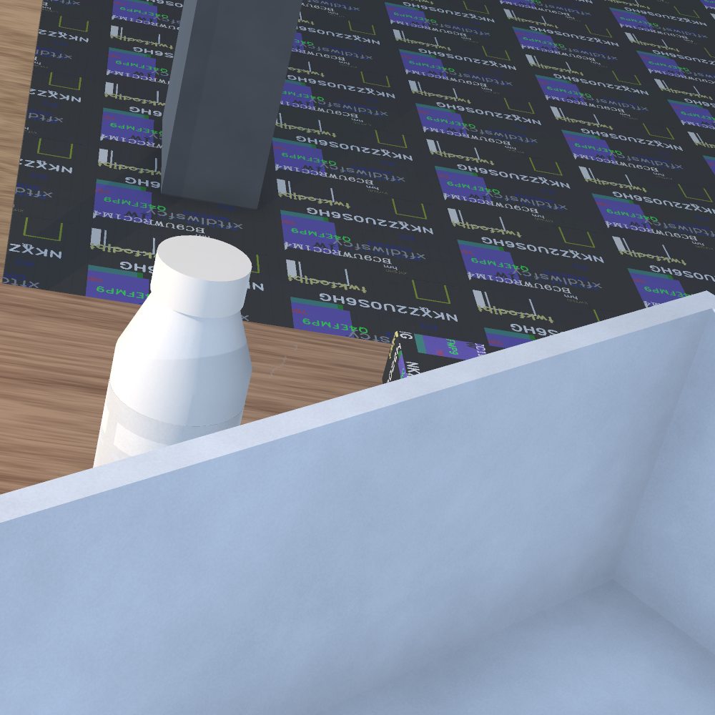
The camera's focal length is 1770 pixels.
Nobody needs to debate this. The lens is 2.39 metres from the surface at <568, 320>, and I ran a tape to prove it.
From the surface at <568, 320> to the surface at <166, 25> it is 1.03 metres.
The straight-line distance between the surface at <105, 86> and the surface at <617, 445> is 2.23 metres.
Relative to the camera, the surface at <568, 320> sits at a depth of 2.39 metres.
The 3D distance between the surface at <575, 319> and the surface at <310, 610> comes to 1.9 metres.
